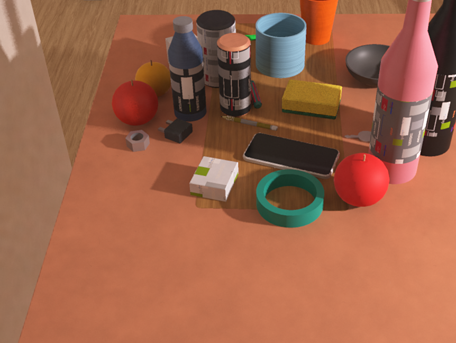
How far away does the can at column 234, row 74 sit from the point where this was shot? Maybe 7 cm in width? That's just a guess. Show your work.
Real size ≈ 5.1 cm
Edges: (218, 75), (250, 74)
Size in the image = sqrt((250 - 218)^2 + (75 - 74)^2) = 32 px
Focal length ≈ 680 px
Depth = focal length * real size / size in the image = 680 * 5.1 / 32 = 108.4 cm
